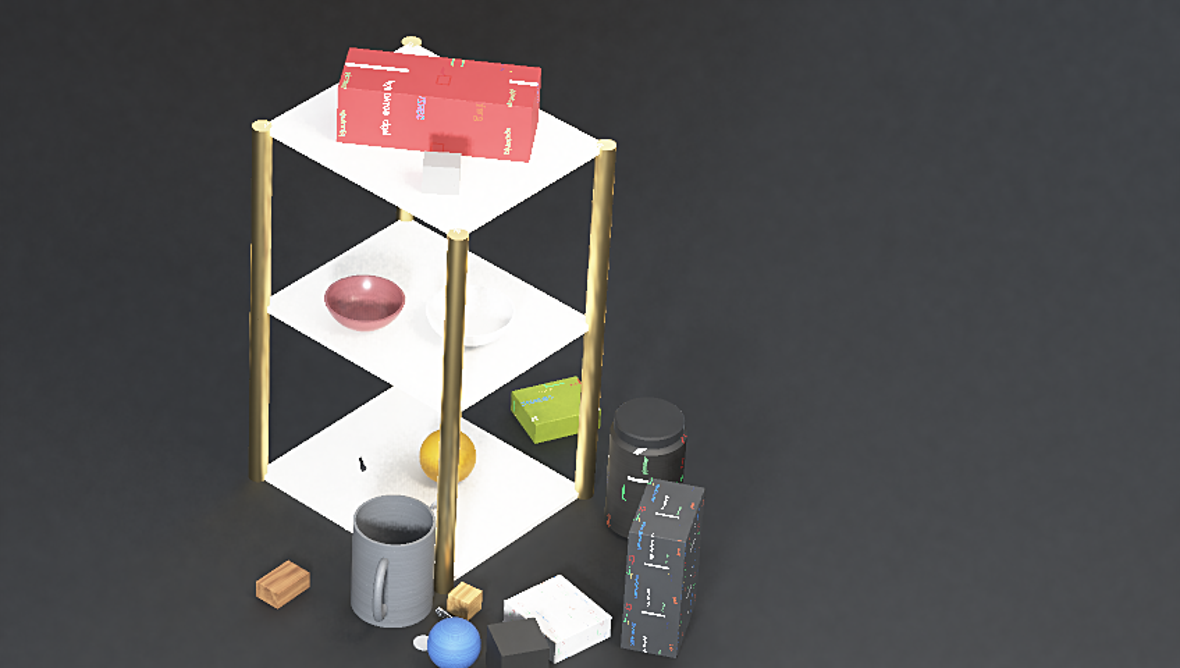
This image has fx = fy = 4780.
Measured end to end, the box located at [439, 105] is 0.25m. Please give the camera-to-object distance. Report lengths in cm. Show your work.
Actual span = 25.0 cm (from the question)
Endpoints: (337, 94), (538, 115)
Apparent span = √((538 - 337)² + (115 - 94)²) = 202 px
Depth = focal length · actual span / apparent span = 4780 · 25.0 / 202 = 591.6 cm
